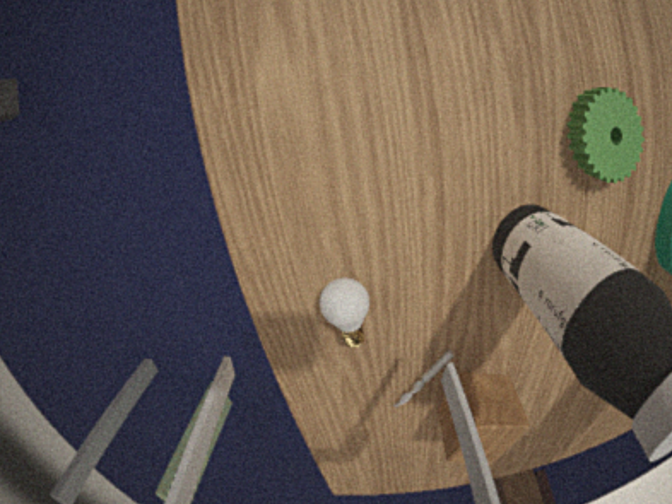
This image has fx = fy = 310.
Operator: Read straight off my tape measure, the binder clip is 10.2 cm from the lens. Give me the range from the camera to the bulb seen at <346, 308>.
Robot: Around 14.8 cm.
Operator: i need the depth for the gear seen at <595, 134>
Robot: Around 10.8 cm.
